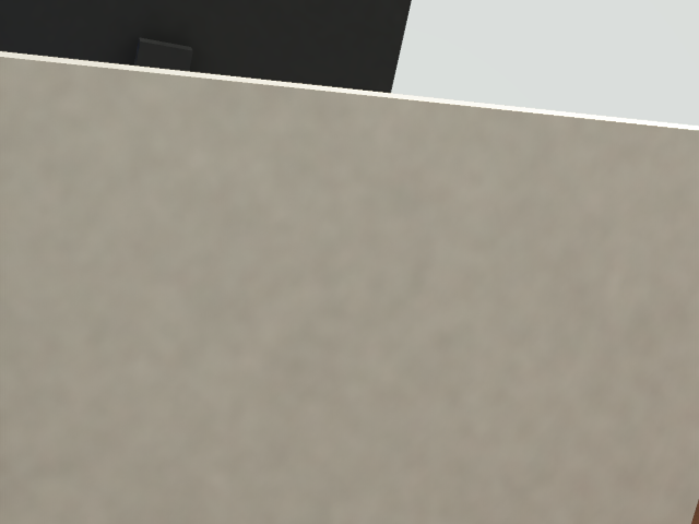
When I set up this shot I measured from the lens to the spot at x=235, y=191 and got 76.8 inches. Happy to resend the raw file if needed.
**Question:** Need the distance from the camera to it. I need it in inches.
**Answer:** That's given as 76.8 inches.

